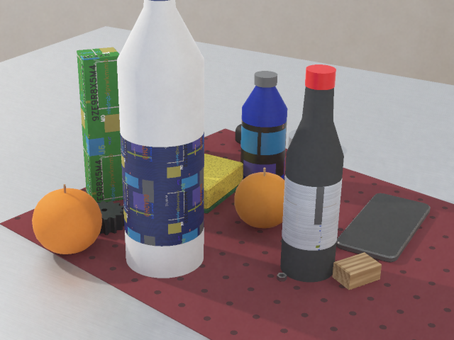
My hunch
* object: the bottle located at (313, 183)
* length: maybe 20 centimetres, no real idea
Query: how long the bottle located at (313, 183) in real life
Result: 23.4 centimetres
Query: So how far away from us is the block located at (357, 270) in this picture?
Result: 81.7 centimetres
